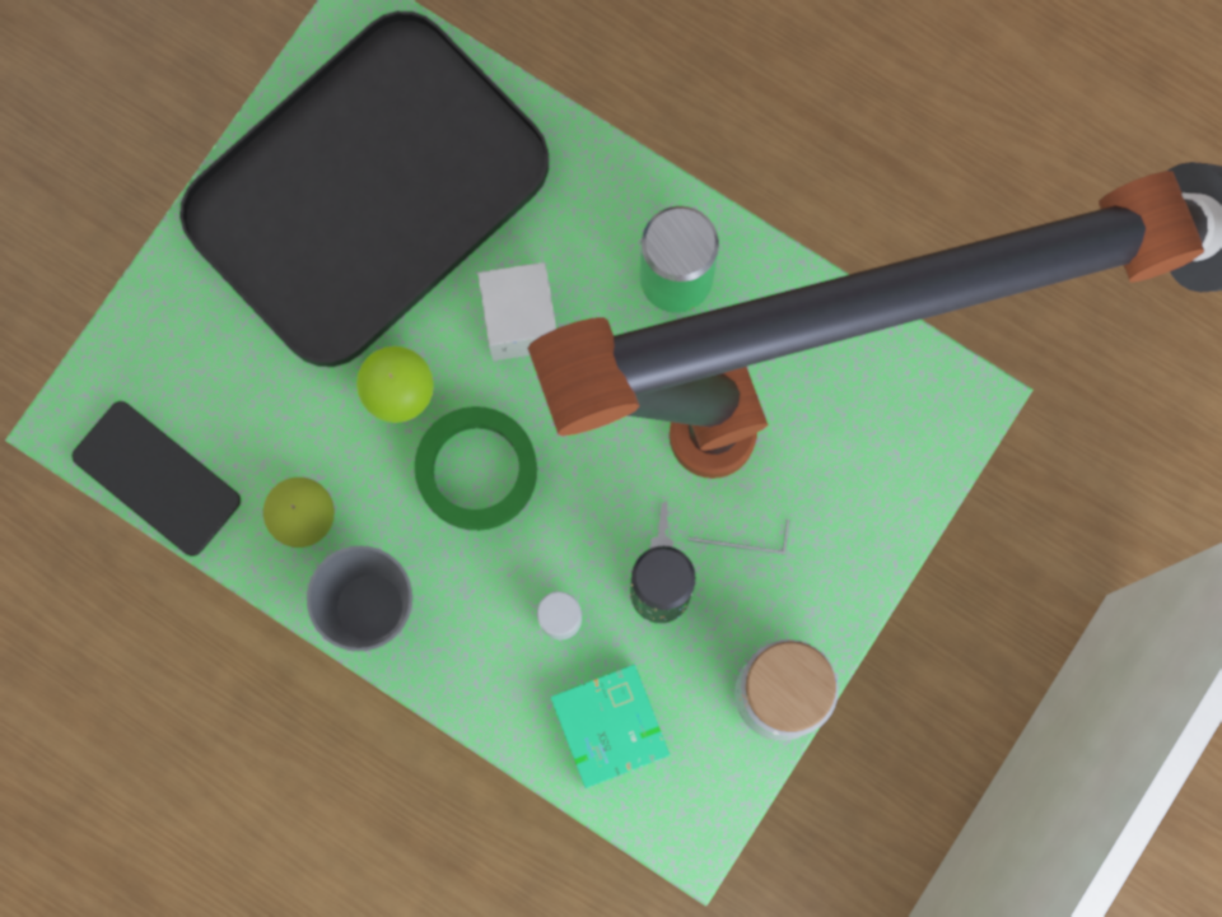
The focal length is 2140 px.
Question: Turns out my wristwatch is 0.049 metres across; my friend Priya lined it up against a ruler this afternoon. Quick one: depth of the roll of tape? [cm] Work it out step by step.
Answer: Real size ~ 10.6 cm
Edge pixels: (421, 495), (530, 441)
Size in pixels = sqrt((530 - 421)**2 + (495 - 441)**2) = 122 px
Depth = focal length * real size / size in pixels = 2140 * 10.6 / 122 = 185.9 cm
